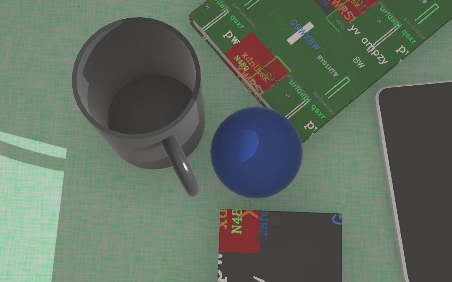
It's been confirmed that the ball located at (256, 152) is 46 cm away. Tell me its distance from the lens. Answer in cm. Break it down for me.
Depth ≈ 46.0 cm (your figure)
Answer: 46.0 cm
